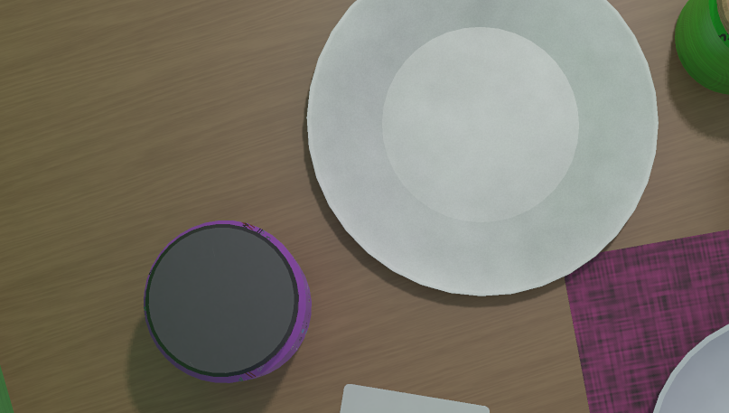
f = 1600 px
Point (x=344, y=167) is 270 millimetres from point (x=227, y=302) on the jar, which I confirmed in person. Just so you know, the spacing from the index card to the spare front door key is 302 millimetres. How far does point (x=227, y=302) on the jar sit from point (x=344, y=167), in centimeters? 27 centimeters
